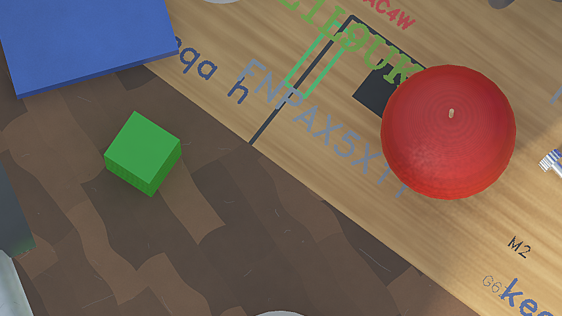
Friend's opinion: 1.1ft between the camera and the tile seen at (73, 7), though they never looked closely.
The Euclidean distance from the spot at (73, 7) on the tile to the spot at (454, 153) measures 0.8ft.
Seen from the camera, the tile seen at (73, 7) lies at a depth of 6.5ft.
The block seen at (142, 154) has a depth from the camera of 6.3ft.
